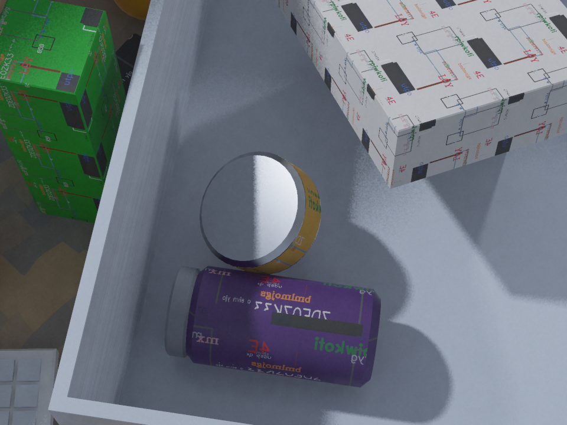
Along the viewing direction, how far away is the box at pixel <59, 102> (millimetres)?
647 mm
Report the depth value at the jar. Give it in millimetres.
704 mm
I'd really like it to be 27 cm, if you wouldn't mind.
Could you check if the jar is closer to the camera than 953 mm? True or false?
true
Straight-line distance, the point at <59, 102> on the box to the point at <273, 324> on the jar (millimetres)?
205 mm
